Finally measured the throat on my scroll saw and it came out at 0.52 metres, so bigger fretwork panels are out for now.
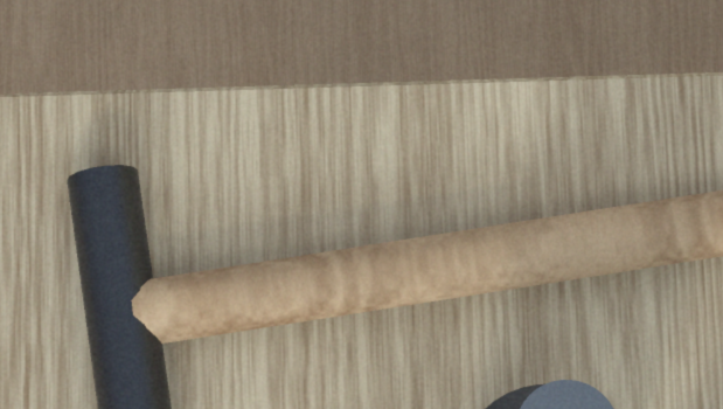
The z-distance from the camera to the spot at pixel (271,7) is 1.97 metres.
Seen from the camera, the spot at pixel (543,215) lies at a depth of 1.05 metres.
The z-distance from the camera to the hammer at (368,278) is 1.02 metres.
